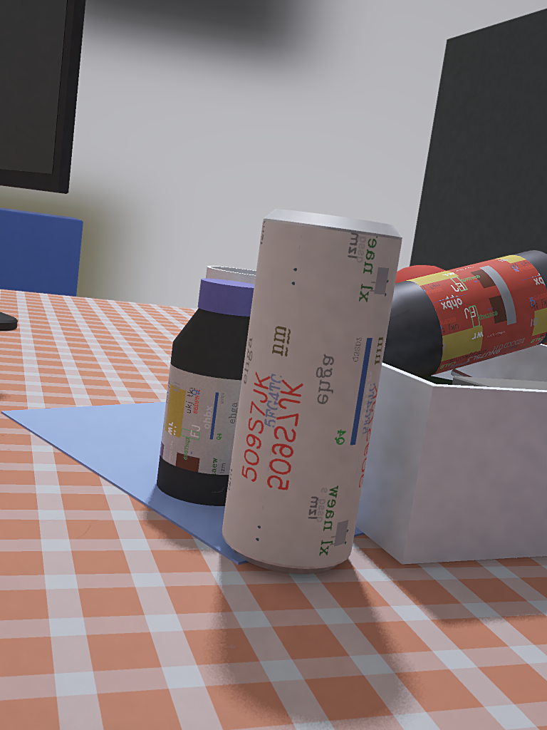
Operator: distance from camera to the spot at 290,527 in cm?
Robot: Around 28.9 cm.
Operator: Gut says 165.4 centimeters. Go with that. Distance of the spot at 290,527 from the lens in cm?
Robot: It's roughly 28.9 cm from the lens.
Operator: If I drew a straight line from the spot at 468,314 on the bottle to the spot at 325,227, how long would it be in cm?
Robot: 18.8 cm
